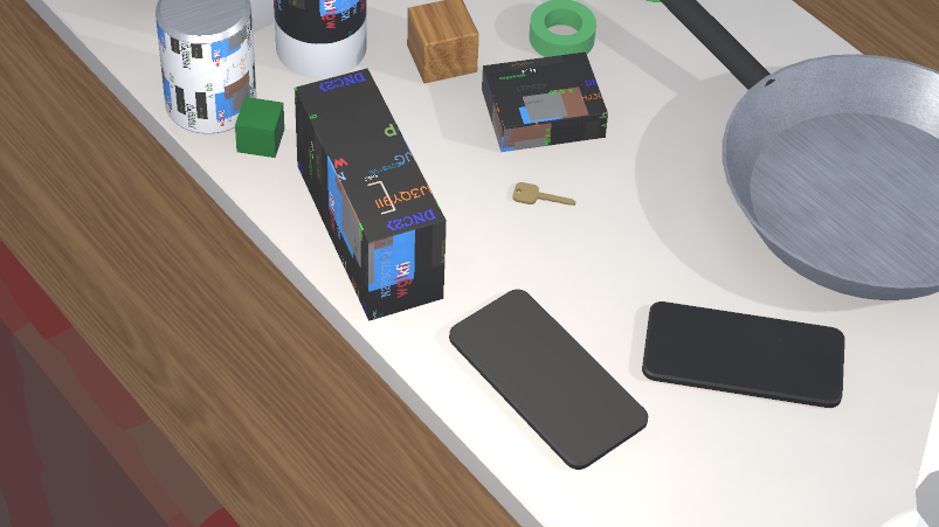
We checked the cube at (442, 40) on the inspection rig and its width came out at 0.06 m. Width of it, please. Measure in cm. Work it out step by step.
True size = 6.0 cm (your figure)
There's nothing to calculate: the width is 6.0 cm.
